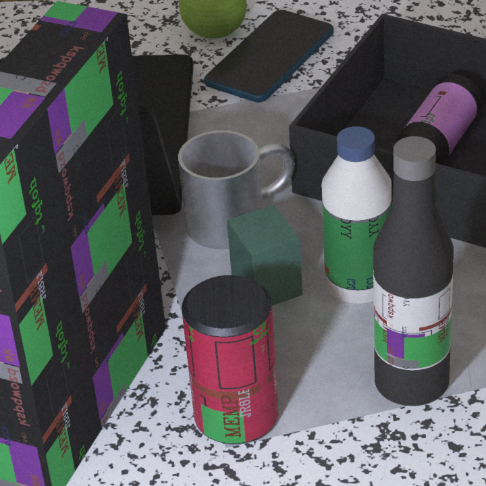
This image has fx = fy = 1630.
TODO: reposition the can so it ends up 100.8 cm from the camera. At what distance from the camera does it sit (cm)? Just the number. 118.5
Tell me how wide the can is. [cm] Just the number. 6.5
